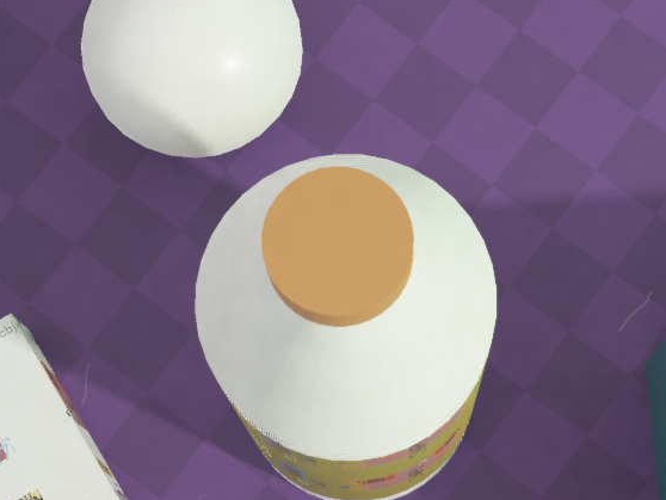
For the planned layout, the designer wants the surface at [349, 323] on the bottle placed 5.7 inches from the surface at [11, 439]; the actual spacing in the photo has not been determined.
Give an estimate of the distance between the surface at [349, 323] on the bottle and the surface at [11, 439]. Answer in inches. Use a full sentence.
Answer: The distance from the surface at [349, 323] on the bottle to the surface at [11, 439] is 7.9 inches.
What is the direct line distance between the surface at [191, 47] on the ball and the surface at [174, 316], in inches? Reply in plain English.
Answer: Straight-line distance, the surface at [191, 47] on the ball to the surface at [174, 316]: 3.6 inches.
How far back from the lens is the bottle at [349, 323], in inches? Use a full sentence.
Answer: Along the camera's viewing axis, the bottle at [349, 323] is 15.8 inches out.
